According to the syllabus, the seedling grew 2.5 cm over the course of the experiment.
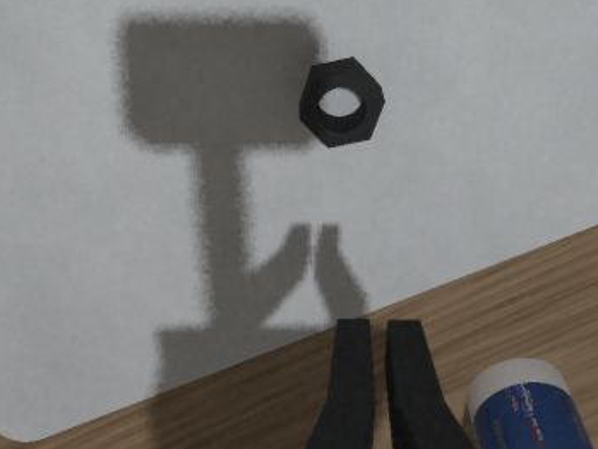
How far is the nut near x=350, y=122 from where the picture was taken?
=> Around 24.8 cm.
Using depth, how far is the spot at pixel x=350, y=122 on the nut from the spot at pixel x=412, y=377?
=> ~13.6 cm
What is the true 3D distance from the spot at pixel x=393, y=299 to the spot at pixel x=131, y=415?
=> approx 13.8 cm
